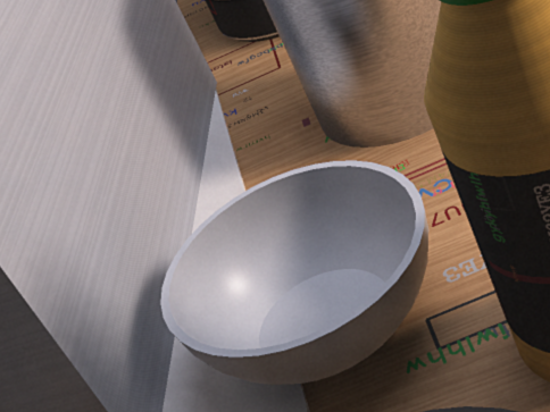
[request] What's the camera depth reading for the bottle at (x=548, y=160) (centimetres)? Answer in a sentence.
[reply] Relative to the camera, the bottle at (x=548, y=160) sits at a depth of 25.7 centimetres.
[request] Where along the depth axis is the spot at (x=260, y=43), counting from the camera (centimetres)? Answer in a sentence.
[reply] The distance between the lens and the spot at (x=260, y=43) is 58 centimetres.
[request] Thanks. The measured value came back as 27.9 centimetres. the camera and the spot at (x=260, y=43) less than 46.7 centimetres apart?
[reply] Yes
